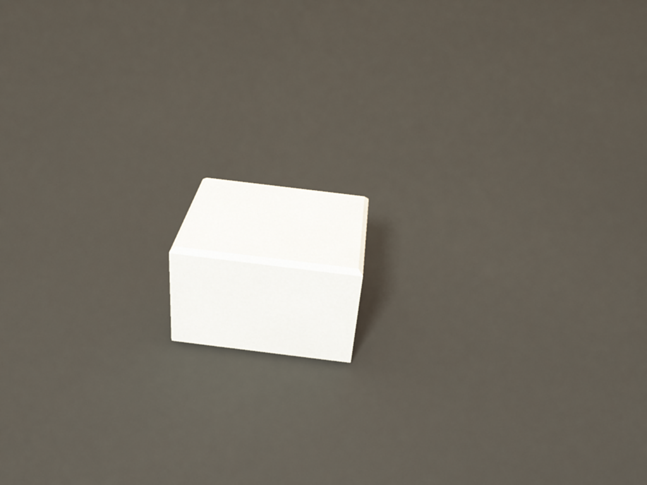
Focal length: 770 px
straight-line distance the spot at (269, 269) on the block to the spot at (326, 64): 21.5 centimeters.
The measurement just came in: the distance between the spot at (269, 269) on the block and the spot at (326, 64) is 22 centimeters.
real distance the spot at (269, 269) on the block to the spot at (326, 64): 22 centimeters.
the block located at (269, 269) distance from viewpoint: 18.5 centimeters.
